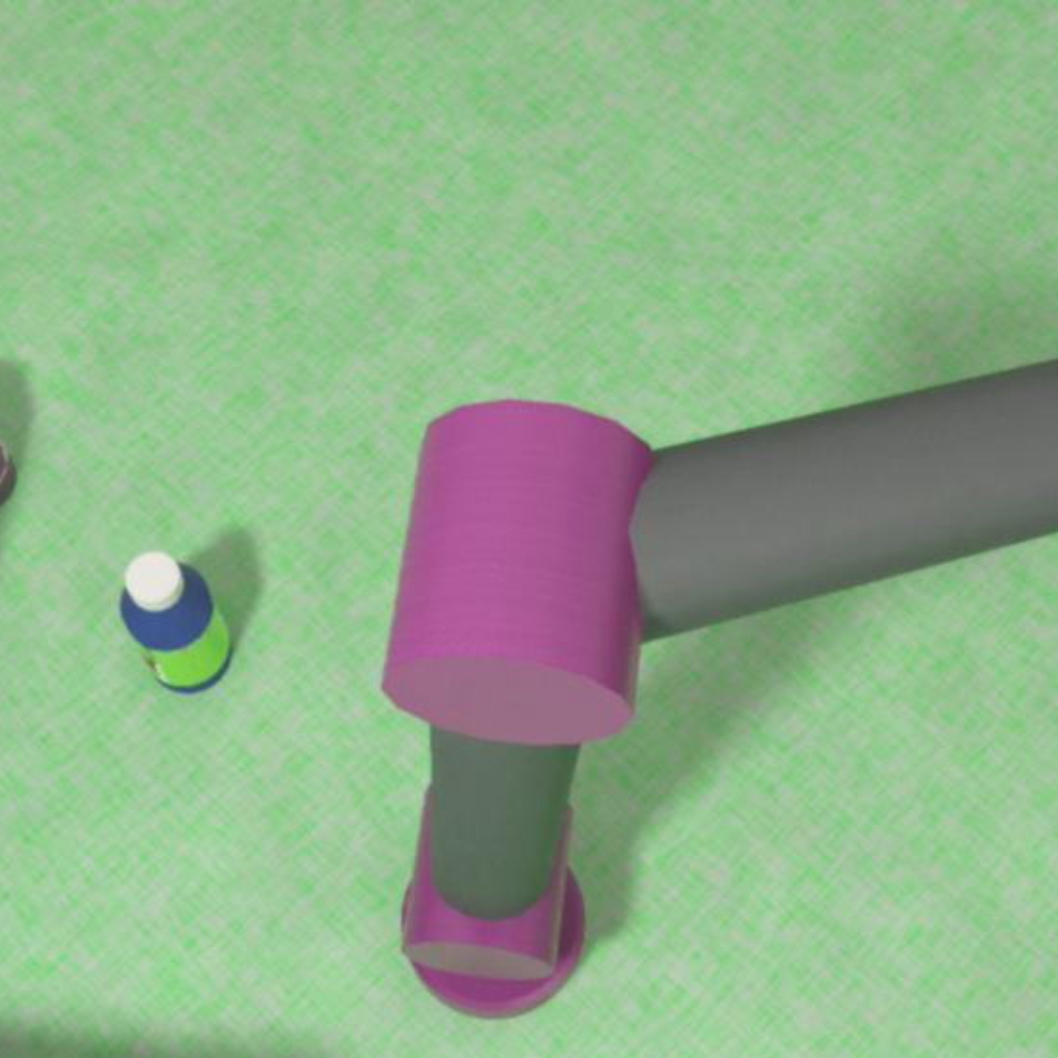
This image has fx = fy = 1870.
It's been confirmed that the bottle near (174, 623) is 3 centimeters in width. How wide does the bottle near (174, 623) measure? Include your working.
Physical size ≈ 3.0 cm (from the question)
There's nothing to calculate: the width is 3.0 cm.
